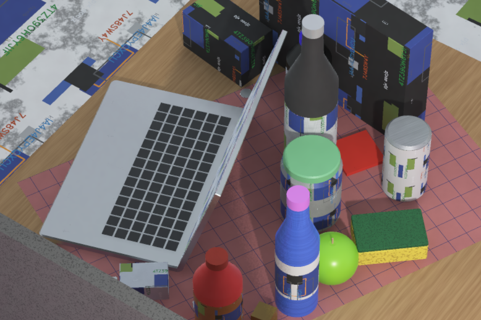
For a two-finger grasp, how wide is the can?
0.06 m
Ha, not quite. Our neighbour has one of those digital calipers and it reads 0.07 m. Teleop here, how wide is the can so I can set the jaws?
0.07 m
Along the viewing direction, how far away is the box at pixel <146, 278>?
2.78 m
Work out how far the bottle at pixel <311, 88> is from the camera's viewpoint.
2.77 m
